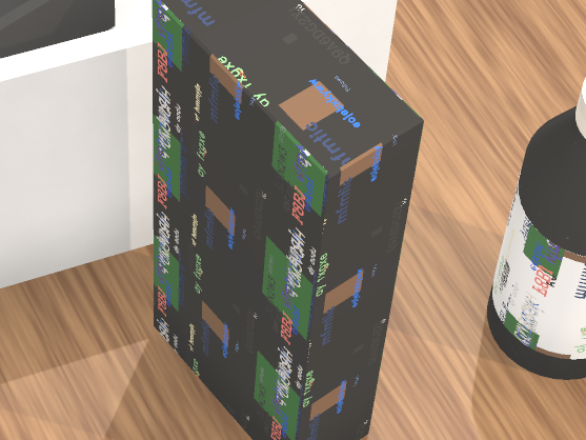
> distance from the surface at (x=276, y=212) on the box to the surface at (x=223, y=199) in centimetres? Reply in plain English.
roughly 3.3 centimeters
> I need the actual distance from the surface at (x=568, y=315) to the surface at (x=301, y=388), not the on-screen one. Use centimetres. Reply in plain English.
Roughly 11.1 centimeters.
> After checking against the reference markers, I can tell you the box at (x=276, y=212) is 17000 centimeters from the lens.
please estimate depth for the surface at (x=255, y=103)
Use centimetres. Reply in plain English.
56.3 centimeters or so.
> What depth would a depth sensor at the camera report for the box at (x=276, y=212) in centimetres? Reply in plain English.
About 58.9 centimeters, going by the photo. Is 17000 centimeters a typo?
